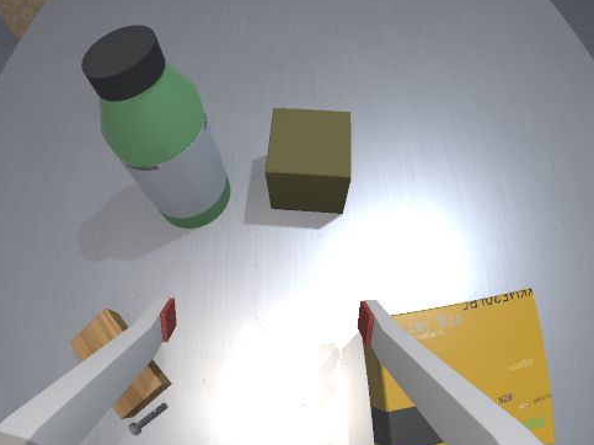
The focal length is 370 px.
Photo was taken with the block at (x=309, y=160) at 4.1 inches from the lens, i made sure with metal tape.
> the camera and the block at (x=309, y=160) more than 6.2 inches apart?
No
